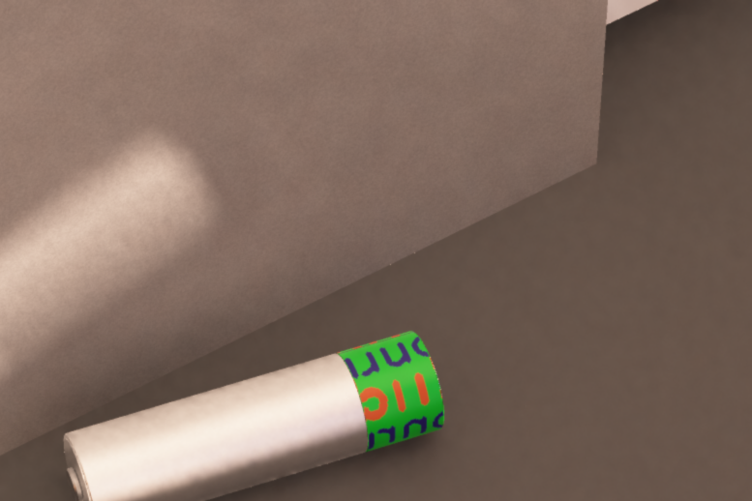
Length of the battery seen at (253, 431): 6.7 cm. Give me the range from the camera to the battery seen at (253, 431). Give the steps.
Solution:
Real span ≈ 6.7 cm (given)
Edge pixels: (70, 486), (436, 377)
Span in the image = sqrt((436 - 70)^2 + (486 - 377)^2) = 382 px
Focal length ≈ 3510 px
Distance = focal length * real span / span in the image = 3510 * 6.7 / 382 = 61.6 cm
